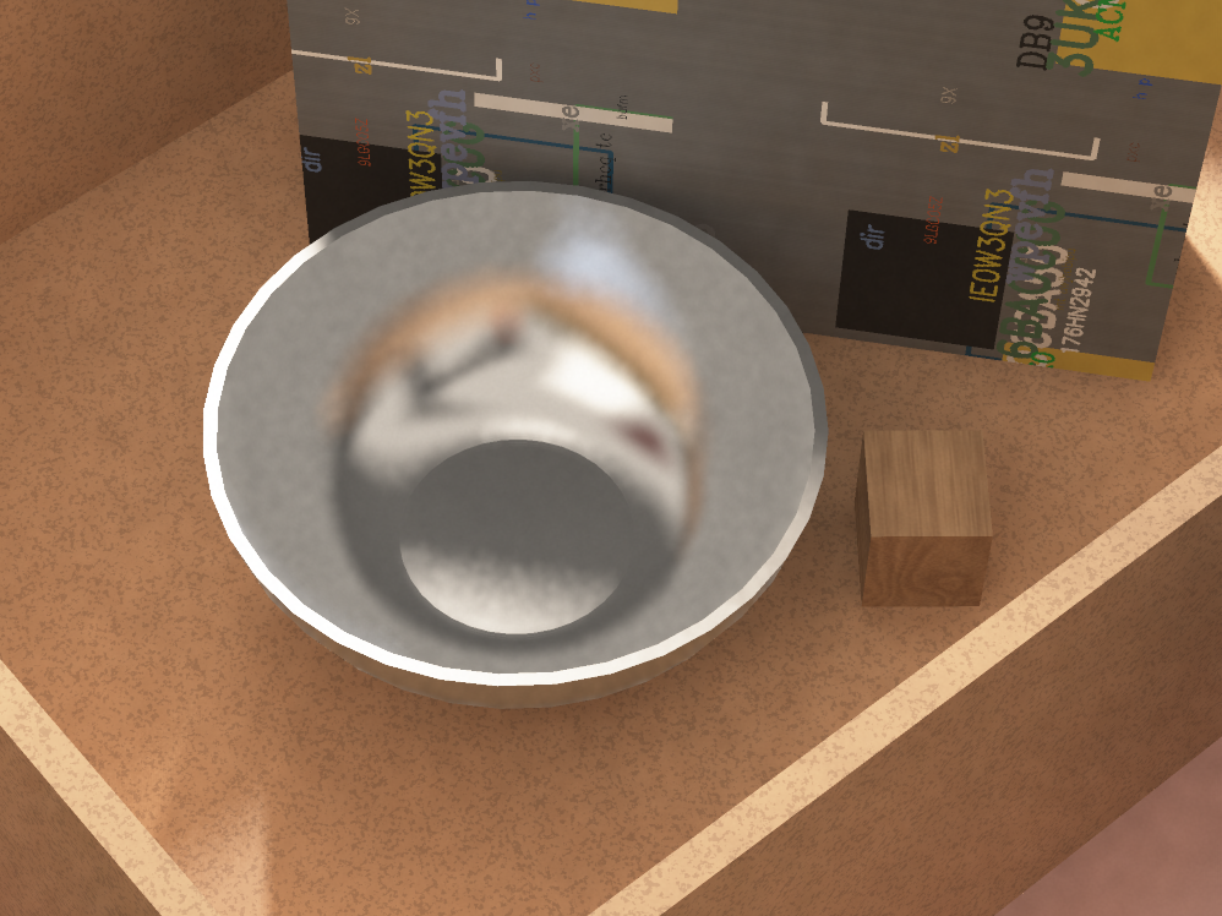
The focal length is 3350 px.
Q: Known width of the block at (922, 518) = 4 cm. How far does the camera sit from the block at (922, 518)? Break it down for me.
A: True size = 4.0 cm (given)
Endpoints: (856, 518), (989, 518)
Size in pixels = 989 − 856 = 133 px
Depth = focal length × true size ÷ size in pixels = 3350 × 4.0 ÷ 133 = 100.8 cm
